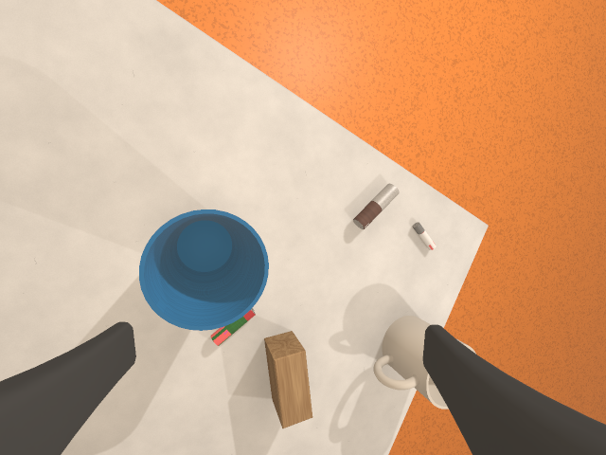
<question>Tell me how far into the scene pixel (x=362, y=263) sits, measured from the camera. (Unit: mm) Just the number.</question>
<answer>373</answer>
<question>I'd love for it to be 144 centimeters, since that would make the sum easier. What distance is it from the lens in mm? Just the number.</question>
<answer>373</answer>
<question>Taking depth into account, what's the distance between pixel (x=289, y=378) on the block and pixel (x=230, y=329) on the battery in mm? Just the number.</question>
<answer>79</answer>
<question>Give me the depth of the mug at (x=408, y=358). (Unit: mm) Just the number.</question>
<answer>348</answer>
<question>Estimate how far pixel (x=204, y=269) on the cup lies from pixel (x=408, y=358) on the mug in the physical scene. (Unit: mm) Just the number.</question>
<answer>259</answer>
